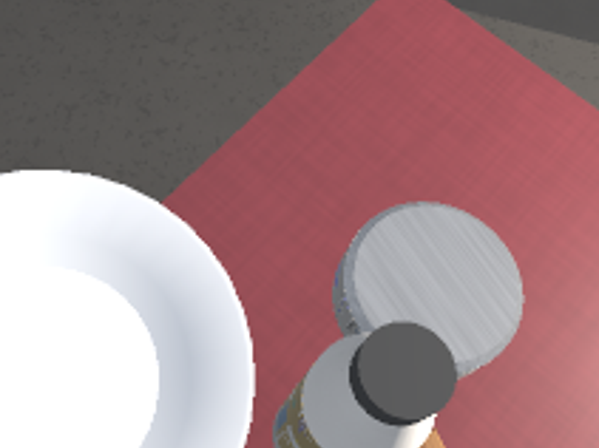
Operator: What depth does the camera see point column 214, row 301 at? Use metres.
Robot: 0.371 m.
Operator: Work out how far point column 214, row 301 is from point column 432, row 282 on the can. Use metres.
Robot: 0.102 m.
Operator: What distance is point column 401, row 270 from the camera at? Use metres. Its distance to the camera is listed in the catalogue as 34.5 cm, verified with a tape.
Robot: 0.345 m.
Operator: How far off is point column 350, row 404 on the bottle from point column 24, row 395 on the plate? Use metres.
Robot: 0.161 m.
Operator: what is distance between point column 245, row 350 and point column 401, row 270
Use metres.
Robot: 0.075 m.
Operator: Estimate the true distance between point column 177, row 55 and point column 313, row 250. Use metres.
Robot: 0.127 m.
